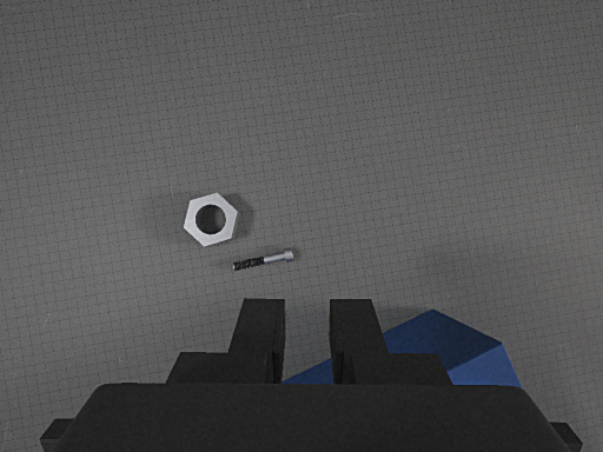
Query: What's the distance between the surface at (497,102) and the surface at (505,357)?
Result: It comes to 0.23 m.
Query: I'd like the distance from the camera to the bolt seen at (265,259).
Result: About 0.28 m from the camera.
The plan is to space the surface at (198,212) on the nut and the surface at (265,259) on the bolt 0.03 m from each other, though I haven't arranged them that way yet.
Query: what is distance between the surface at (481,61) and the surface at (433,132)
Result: They're about 0.08 m apart.
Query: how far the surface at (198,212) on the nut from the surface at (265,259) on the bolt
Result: roughly 0.07 m
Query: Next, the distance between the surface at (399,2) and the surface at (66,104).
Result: I'd say 0.31 m.
